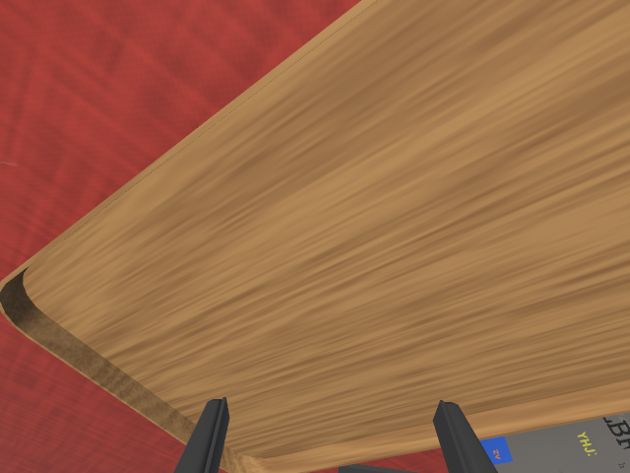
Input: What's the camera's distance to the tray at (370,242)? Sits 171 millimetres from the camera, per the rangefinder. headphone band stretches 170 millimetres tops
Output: 171 millimetres
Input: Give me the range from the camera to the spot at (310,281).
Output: 189 millimetres
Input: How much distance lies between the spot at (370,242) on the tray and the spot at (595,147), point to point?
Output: 99 millimetres
